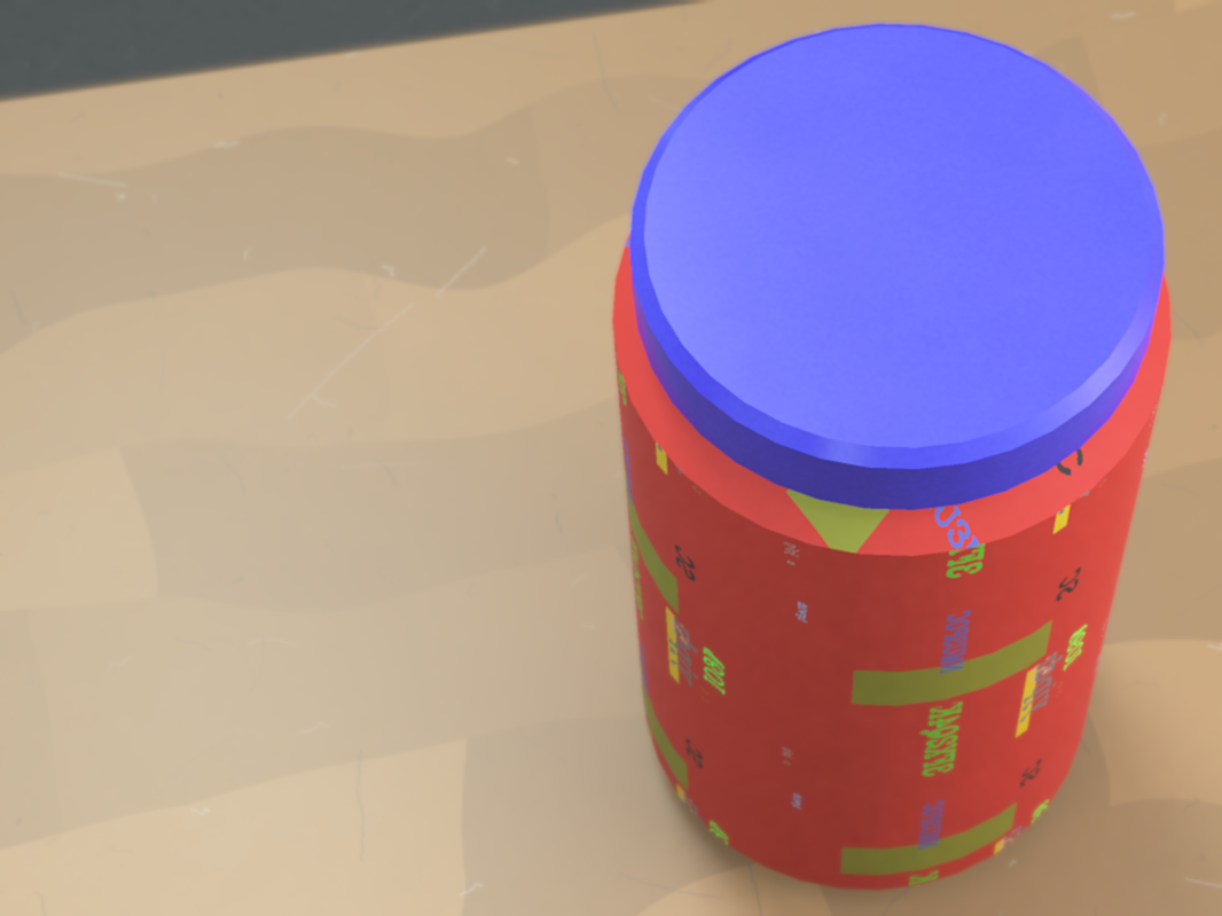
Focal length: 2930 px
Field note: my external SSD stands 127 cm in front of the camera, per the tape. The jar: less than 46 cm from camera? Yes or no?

yes

